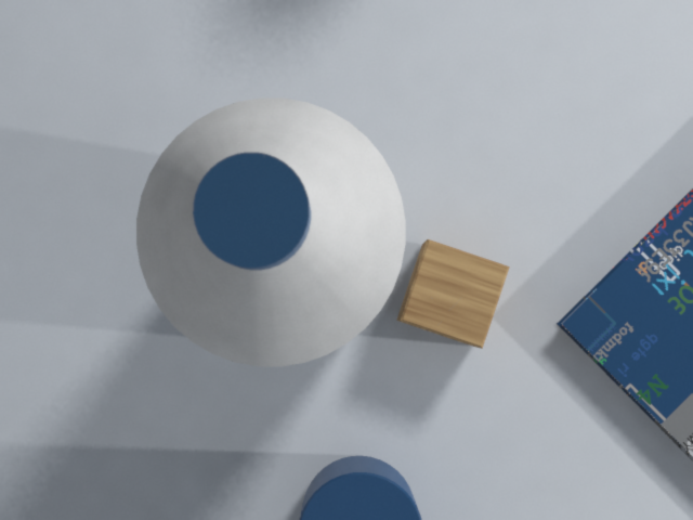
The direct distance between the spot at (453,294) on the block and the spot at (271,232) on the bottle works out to 0.278 meters.
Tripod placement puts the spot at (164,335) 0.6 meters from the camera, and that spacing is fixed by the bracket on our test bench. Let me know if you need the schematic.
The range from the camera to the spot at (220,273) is 0.323 meters.
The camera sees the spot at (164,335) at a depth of 0.6 meters.
